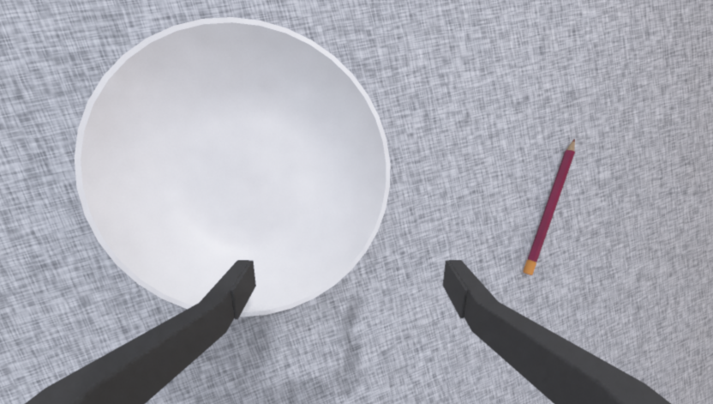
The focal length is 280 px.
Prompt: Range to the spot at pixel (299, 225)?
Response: Around 219mm.

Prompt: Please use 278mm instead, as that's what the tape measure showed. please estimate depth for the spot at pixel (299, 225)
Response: According to the information above, 278mm.

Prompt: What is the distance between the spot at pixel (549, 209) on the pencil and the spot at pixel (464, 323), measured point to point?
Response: 167mm

